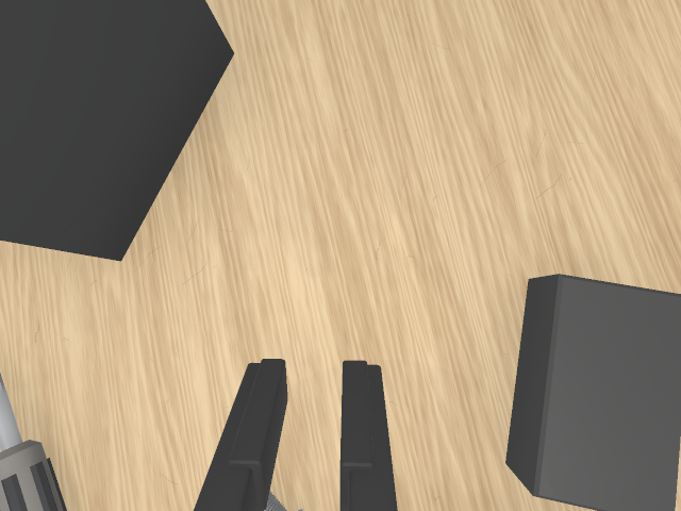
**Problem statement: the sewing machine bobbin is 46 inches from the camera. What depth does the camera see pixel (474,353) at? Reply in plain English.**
The z-distance from the camera to pixel (474,353) is 5.9 inches.

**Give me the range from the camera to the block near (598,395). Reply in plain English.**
Along the camera's viewing axis, the block near (598,395) is 4.7 inches out.

